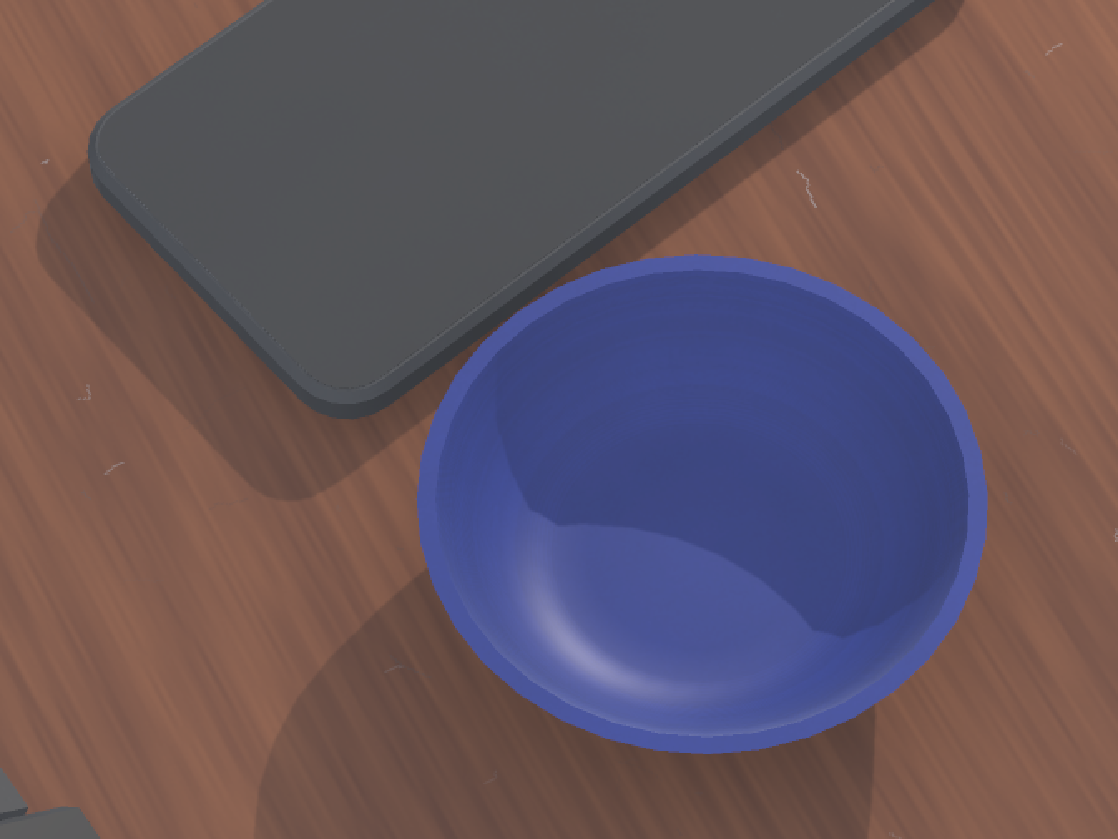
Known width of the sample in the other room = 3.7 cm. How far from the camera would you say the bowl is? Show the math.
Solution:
Actual size ≈ 9.1 cm
Opposite edges: (419, 485), (986, 523)
Apparent size = √((986 − 419)² + (523 − 485)²) = 568 px
Focal length ≈ 4510 px
Depth = focal length × actual size / apparent size = 4510 × 9.1 / 568 = 72.3 cm
